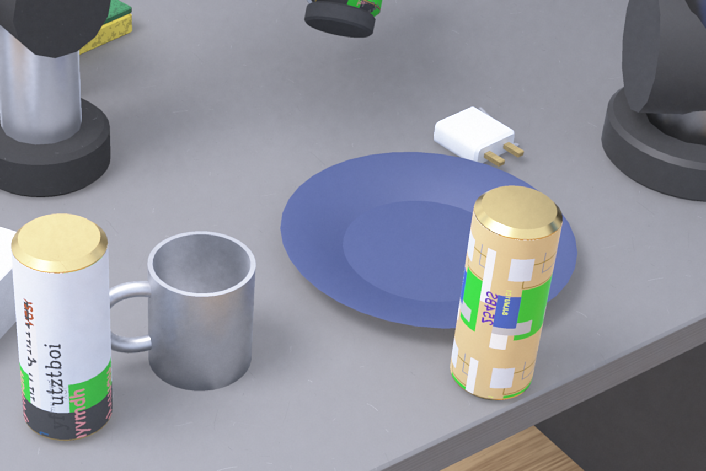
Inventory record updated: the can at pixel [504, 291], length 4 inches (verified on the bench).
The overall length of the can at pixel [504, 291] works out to 4 inches.
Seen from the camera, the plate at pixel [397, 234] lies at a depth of 31 inches.
